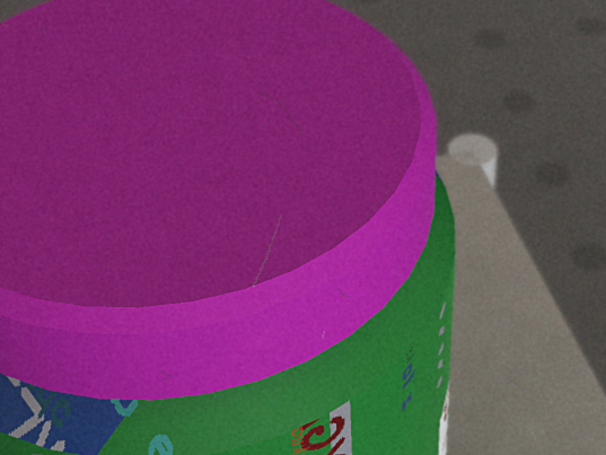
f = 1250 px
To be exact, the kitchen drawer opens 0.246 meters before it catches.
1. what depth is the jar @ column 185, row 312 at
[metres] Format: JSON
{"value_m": 0.134}
